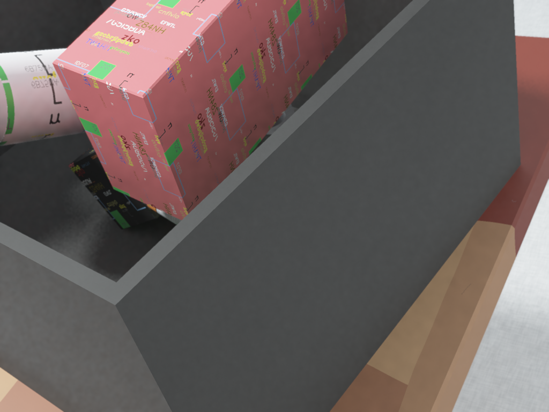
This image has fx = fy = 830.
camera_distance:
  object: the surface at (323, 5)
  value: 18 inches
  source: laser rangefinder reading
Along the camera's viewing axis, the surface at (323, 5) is 18 inches out.
